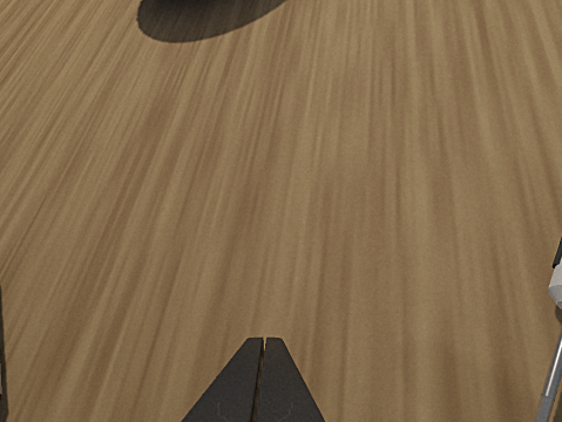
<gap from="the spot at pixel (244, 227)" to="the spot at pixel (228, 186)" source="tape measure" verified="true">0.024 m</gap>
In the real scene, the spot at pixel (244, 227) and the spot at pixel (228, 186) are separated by 0.024 m, point to point.
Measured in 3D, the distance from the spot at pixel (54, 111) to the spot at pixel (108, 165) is 0.078 m.
